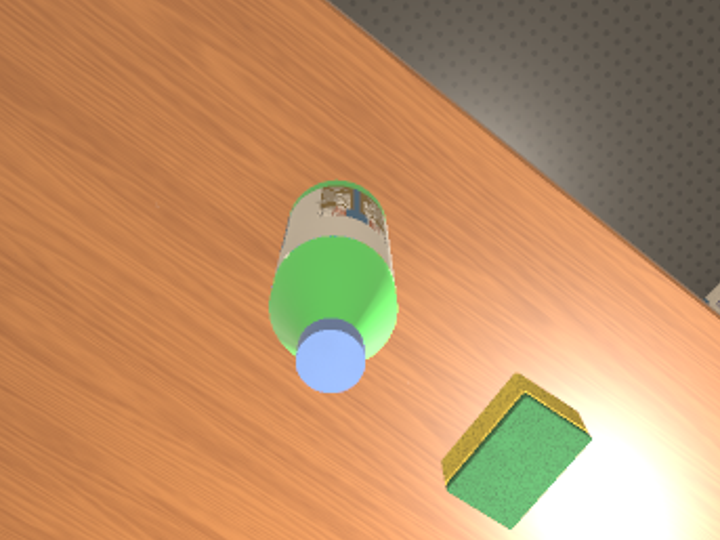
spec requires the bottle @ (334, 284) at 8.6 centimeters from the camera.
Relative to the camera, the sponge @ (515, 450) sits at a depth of 57.5 centimeters.
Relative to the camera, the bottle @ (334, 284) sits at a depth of 40.4 centimeters.
